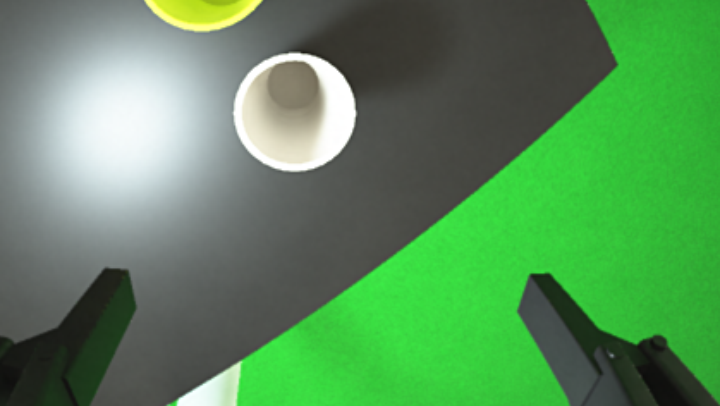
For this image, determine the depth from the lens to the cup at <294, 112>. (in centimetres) 32.7
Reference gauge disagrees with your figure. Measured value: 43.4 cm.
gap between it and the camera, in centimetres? 43.4
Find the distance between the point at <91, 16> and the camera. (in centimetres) 36.7
